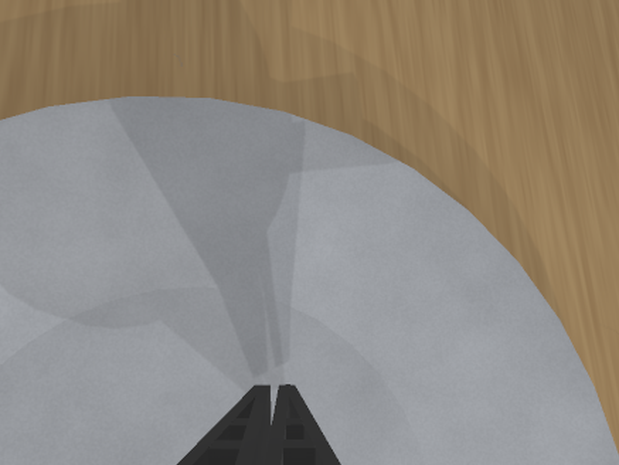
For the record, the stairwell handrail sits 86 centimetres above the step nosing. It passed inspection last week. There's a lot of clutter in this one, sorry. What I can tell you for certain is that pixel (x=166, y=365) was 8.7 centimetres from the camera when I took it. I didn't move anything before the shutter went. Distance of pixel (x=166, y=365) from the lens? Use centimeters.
8.7 centimetres.
